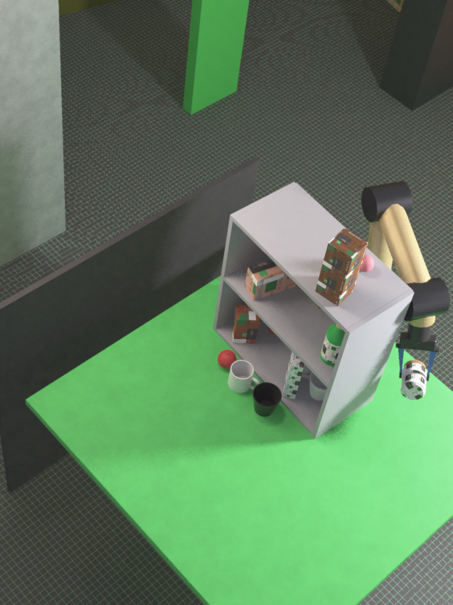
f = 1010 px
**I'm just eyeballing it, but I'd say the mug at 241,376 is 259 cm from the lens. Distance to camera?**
Around 320 cm

